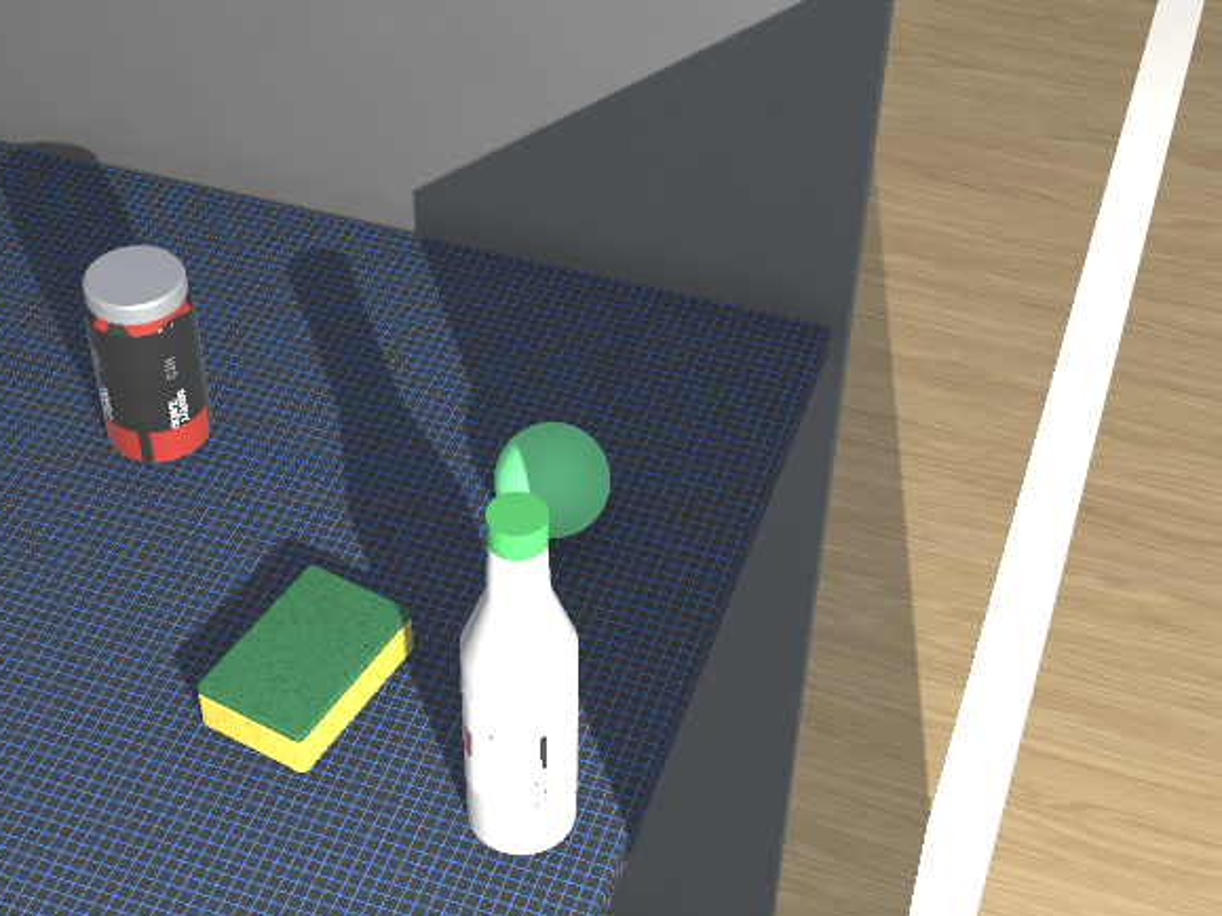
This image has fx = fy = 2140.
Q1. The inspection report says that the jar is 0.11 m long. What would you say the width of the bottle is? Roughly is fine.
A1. about 0.05 m

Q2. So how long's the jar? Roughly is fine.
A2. 0.11 m

